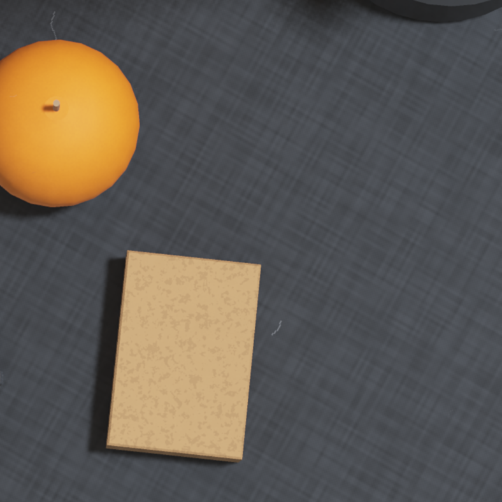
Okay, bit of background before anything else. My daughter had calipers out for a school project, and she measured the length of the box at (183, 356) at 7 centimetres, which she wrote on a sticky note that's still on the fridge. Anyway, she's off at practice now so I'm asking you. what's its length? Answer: 7 centimetres.
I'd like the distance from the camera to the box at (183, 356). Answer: 92.5 centimetres.
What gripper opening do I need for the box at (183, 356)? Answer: 4.8 centimetres.
